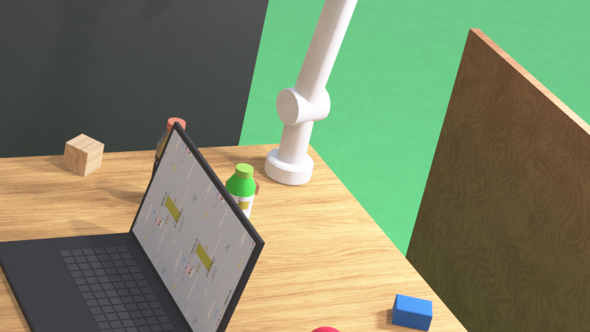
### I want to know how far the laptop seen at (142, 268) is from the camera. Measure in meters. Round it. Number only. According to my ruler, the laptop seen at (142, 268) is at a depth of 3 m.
3

